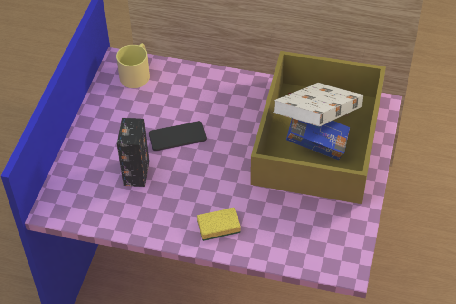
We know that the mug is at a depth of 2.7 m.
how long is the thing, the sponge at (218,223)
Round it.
0.1 m
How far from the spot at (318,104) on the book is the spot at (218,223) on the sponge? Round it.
0.4 m
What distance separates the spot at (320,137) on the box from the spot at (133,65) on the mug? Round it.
0.6 m
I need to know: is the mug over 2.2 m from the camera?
Yes
